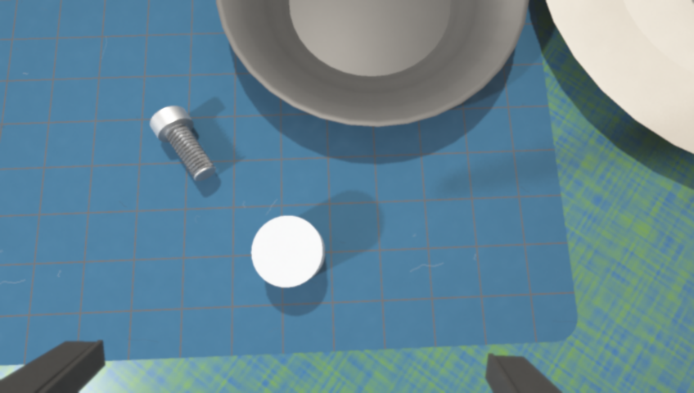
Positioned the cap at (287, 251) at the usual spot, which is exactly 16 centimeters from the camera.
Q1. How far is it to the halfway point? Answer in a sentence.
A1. Going by the figure you gave, it's 8 centimeters.

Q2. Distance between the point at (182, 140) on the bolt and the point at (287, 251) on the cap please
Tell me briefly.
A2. 7.8 centimeters

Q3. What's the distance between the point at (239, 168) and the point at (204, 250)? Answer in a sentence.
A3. I get 4.6 centimeters.

